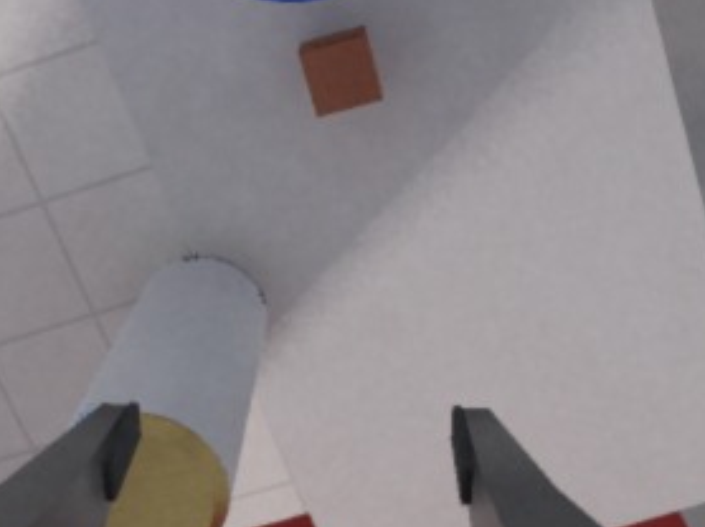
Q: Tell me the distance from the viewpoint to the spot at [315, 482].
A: roughly 420 mm
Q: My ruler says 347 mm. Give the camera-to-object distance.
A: 347 mm
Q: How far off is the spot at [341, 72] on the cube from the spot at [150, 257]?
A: roughly 96 mm
